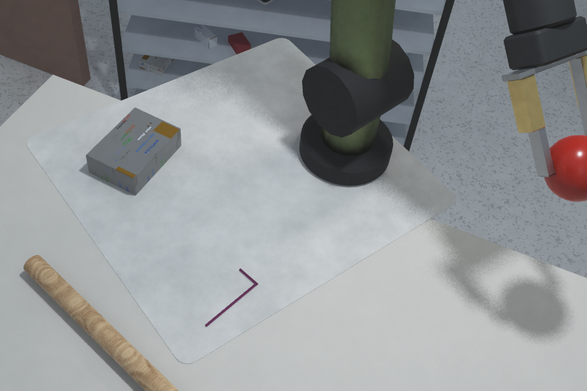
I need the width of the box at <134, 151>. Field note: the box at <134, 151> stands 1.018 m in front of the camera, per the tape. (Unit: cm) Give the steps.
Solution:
Depth = 101.8 cm (as stated)
Endpoints: (105, 180), (161, 119)
Size in the image = sqrt((161 - 105)^2 + (180 - 119)^2) = 83 px
Focal length: about 750 px
True size = depth * size in the image / focal length = 101.8 * 83 / 750 = 11.3 cm
